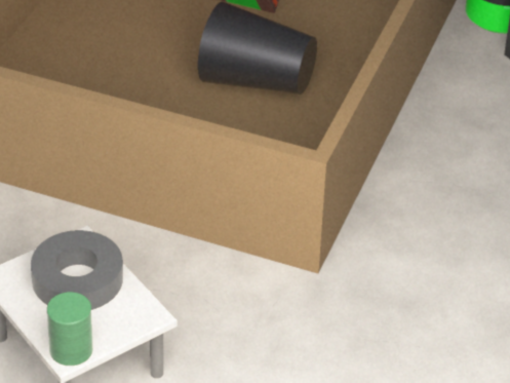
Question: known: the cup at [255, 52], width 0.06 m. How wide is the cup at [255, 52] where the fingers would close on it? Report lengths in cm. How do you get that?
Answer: Physical size = 6.0 cm (from the question)
No estimate is needed, so the answer is 6.0 cm.
